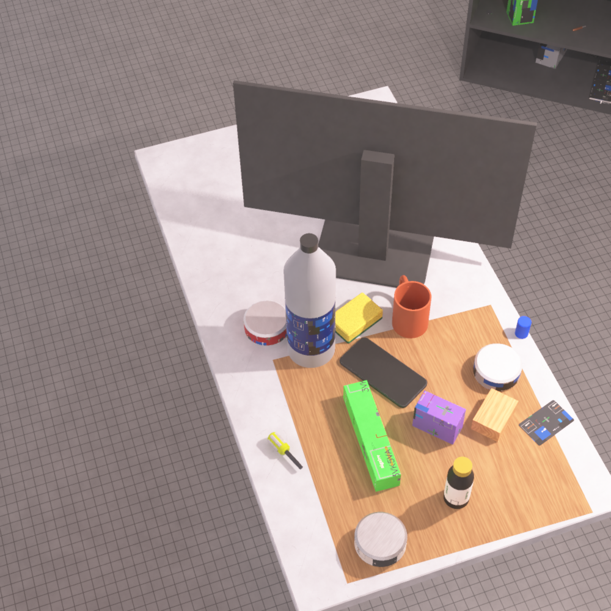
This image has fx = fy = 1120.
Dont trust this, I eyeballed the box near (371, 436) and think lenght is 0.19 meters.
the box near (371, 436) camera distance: 1.91 meters
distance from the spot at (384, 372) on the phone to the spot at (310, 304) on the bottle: 0.23 meters
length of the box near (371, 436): 0.2 meters
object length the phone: 0.15 meters
